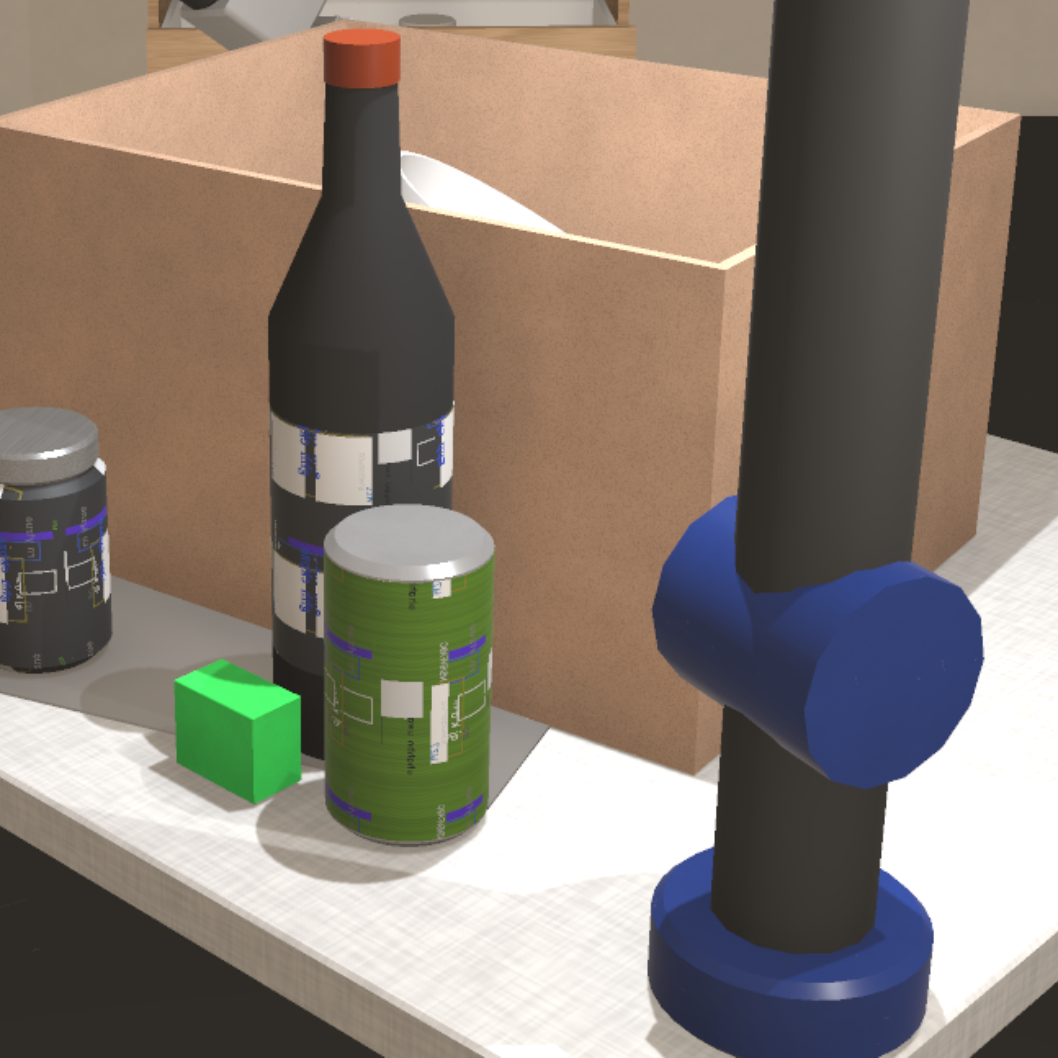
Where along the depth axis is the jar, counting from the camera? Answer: Approx. 39.6in
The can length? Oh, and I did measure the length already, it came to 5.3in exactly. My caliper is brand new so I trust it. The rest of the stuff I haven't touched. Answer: 5.3in
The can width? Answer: Approx. 2.6in
